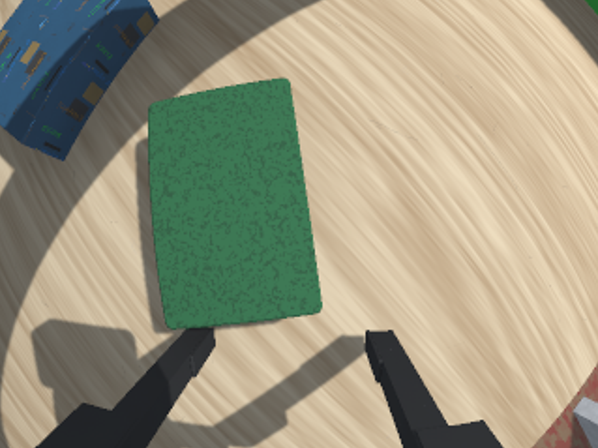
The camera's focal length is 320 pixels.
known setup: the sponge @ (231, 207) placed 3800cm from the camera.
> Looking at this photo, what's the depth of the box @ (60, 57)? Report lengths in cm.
Around 13.3cm
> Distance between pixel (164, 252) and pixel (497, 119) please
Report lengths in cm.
Around 20.7cm
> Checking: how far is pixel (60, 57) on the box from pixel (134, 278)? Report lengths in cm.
Around 13.7cm
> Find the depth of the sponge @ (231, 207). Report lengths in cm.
About 13.8cm, going by the photo. Is 3800cm a typo?
